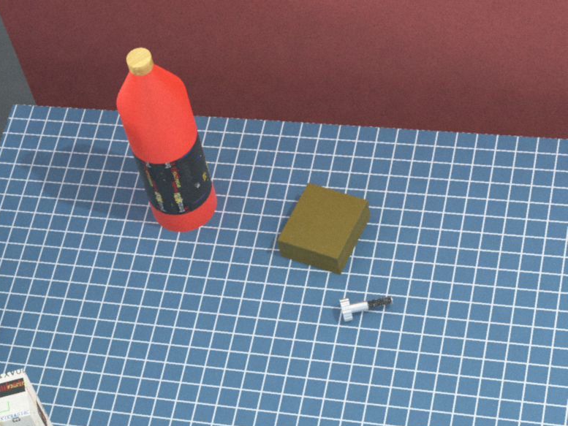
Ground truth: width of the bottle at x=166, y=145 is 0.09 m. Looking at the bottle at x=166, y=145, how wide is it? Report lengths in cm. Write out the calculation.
Real size = 9.0 cm (from the question)
So the width is 9.0 cm.
